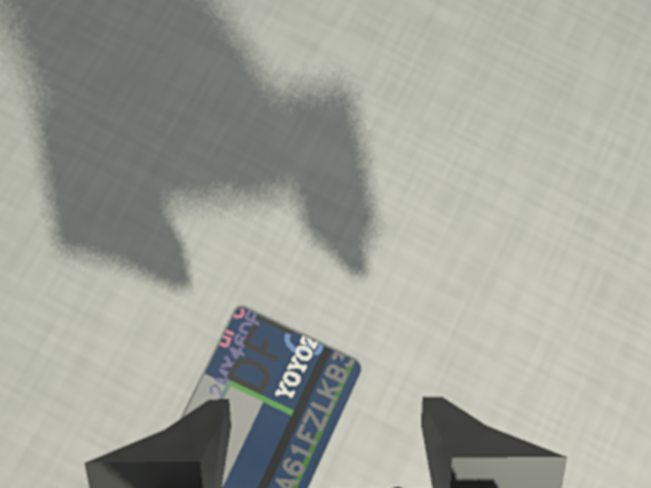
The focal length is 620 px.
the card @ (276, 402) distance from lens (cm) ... 23
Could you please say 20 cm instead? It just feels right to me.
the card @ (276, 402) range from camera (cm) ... 23
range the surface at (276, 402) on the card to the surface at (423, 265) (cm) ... 8
